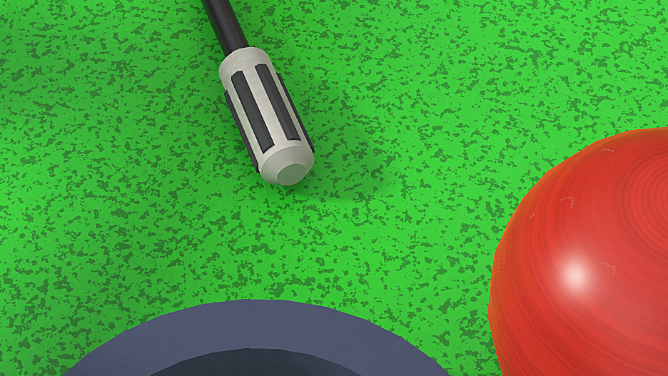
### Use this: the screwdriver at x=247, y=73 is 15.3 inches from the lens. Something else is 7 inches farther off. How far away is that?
22.3 inches

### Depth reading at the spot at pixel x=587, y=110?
~15.8 inches

